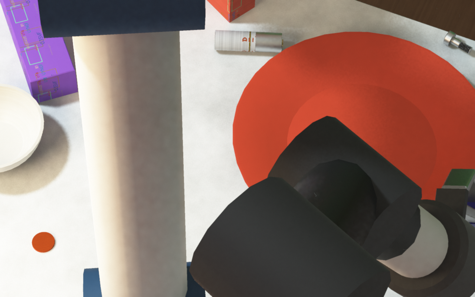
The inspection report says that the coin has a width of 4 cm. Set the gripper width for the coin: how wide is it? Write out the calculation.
Physical size ≈ 4.0 cm (your figure)
So the width is 4.0 cm.
